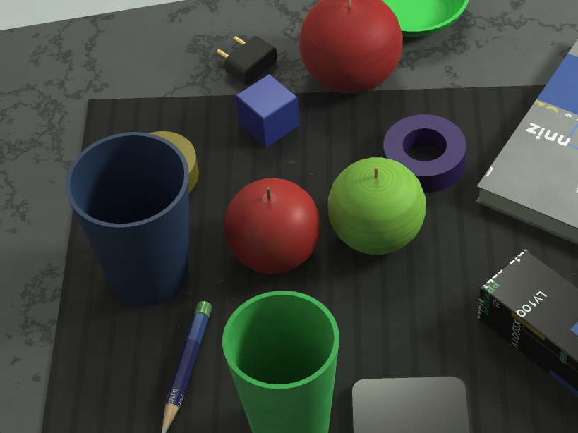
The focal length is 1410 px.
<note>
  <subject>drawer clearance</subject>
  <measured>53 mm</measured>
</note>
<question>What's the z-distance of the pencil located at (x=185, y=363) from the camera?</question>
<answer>933 mm.</answer>
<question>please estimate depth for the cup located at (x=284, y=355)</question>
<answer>886 mm.</answer>
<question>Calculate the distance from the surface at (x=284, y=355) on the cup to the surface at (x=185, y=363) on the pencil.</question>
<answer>81 mm.</answer>
